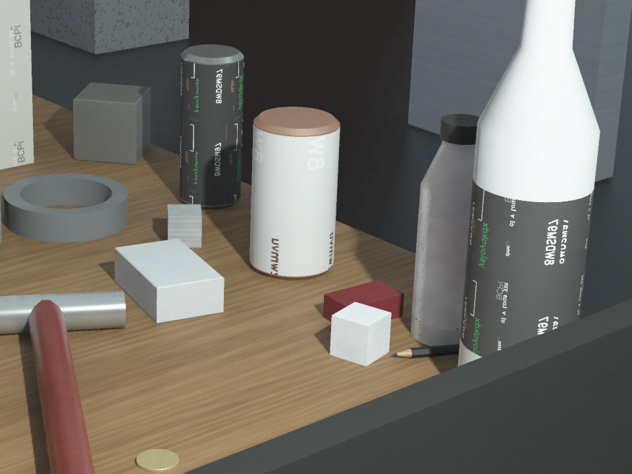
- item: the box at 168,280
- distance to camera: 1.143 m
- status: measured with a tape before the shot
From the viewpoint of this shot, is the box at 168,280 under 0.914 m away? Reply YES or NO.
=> NO
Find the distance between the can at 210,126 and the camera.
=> 1.336 m
